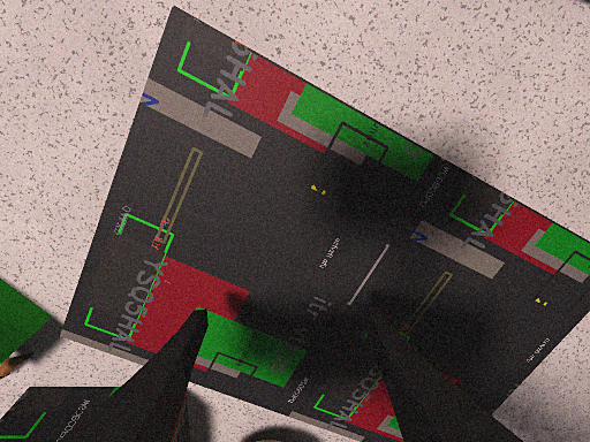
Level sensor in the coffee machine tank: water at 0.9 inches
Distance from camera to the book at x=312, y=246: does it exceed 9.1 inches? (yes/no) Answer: no
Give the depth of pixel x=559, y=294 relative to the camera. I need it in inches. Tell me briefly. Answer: Pixel x=559, y=294 is at a depth of 6.5 inches.
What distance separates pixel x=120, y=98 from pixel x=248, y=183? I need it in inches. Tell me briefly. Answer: A straight line from pixel x=120, y=98 to pixel x=248, y=183 would be 2.8 inches long.
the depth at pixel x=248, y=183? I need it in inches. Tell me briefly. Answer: Seen from the camera, pixel x=248, y=183 lies at a depth of 5.6 inches.
